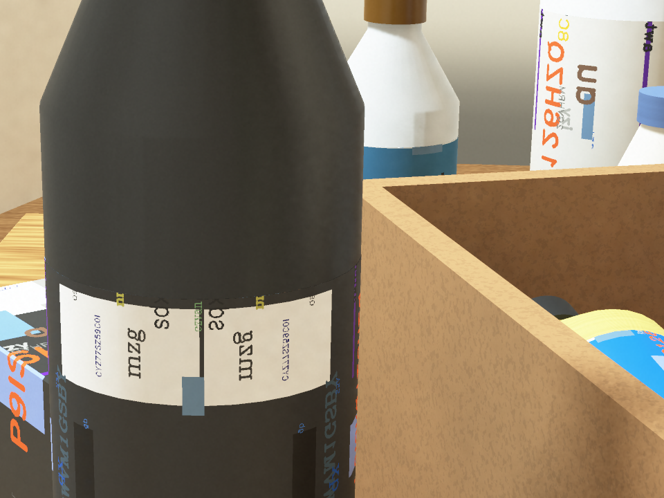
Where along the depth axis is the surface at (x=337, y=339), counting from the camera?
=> 347 millimeters
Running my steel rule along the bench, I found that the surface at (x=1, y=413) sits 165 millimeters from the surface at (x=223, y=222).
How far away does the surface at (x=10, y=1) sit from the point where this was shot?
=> 4324 millimeters
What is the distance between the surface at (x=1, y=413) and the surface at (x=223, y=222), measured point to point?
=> 165 millimeters
